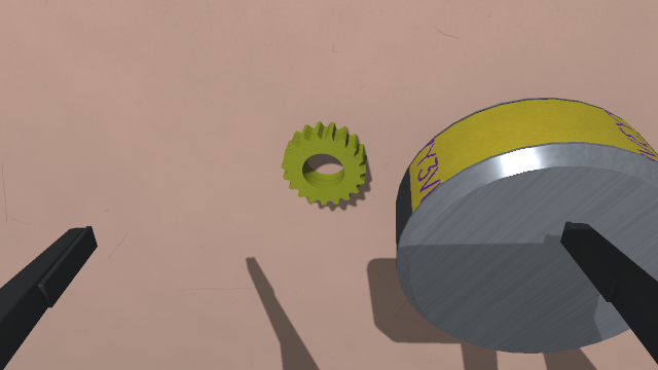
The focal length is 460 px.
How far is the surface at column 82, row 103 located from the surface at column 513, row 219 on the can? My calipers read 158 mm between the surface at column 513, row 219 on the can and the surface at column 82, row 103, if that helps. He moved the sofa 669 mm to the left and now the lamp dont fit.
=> 158 mm.
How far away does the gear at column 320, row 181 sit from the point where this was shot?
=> About 175 mm.
